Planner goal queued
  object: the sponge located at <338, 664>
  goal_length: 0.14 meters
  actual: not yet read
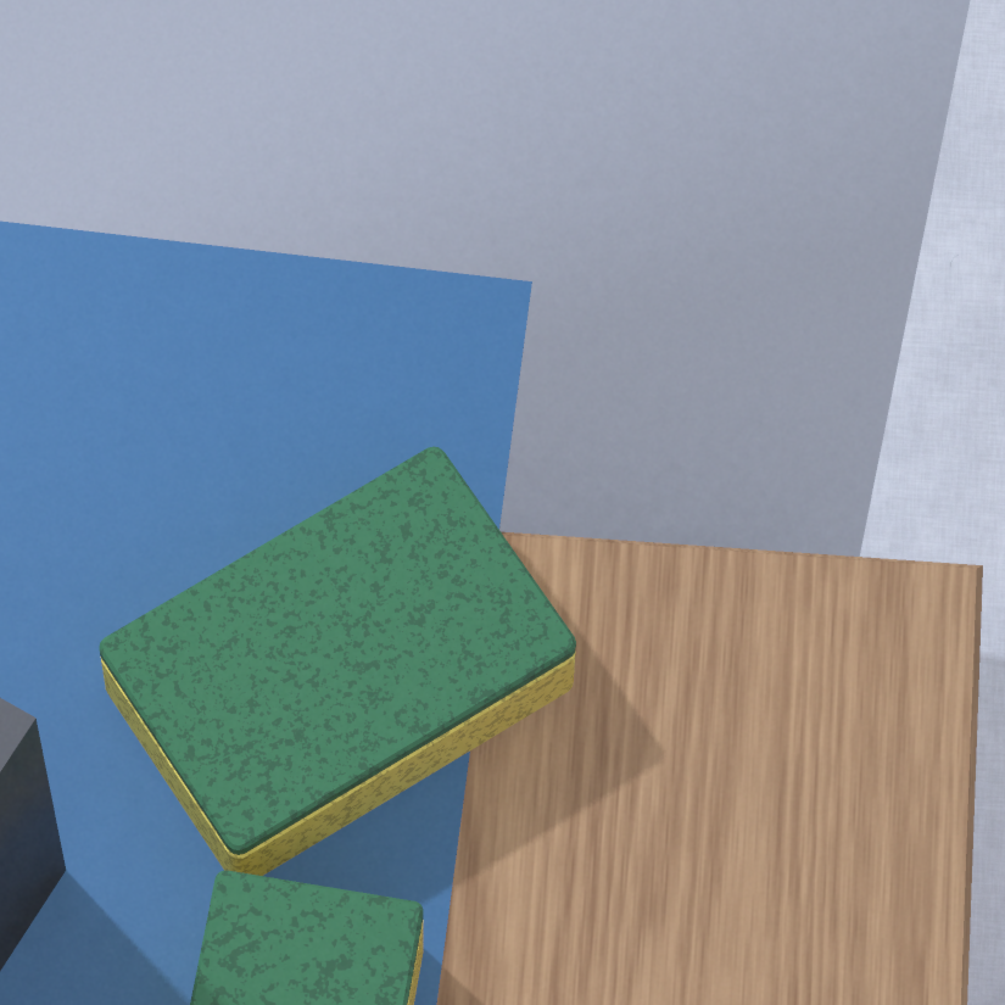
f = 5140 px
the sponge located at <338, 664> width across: 0.08 meters
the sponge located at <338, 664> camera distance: 1.43 meters
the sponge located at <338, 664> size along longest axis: 0.12 meters
